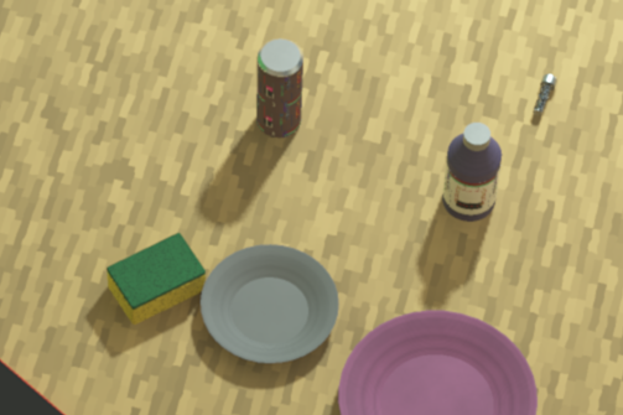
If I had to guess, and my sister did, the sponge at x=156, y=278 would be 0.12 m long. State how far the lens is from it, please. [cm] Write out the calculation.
Physical size ≈ 10.2 cm
Edges: (116, 298), (196, 258)
Size in pixels = √((196 - 116)² + (298 - 258)²) = 89 px
Focal length ≈ 2960 px
Distance = focal length · physical size / size in pixels = 2960 · 10.2 / 89 = 339.2 cm
